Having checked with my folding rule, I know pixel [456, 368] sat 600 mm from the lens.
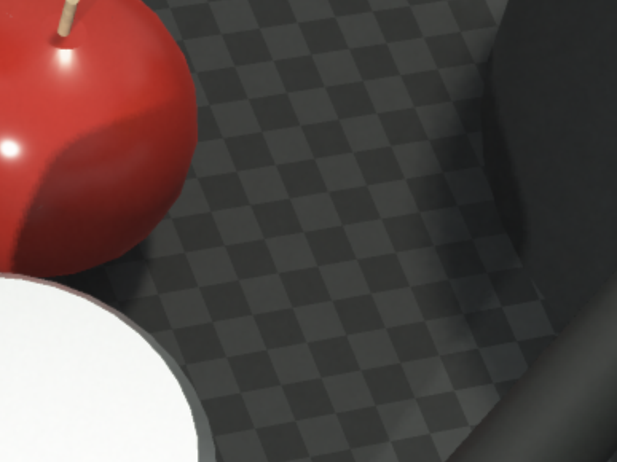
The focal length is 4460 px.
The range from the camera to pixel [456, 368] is 600 mm.
